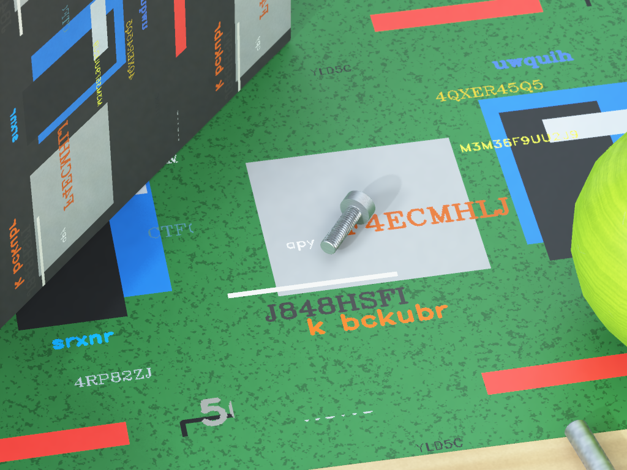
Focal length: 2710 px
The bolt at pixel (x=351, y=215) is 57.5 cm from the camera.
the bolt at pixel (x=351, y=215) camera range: 57.5 cm
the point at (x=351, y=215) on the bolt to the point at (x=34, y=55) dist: 8.6 cm
